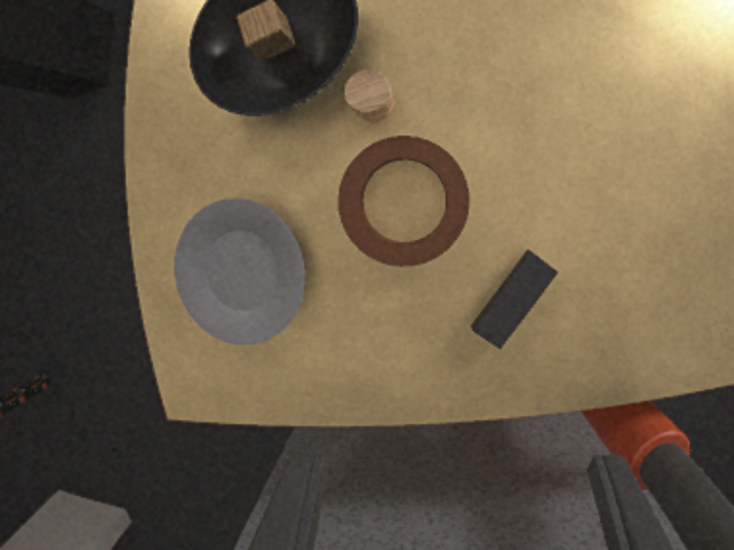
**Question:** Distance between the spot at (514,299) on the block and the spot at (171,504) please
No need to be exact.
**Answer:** It comes to 199 cm.

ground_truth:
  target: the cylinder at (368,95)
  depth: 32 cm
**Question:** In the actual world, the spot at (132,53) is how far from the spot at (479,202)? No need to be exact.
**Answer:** 42 cm

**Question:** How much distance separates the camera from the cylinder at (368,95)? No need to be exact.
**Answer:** It's 32 cm away.

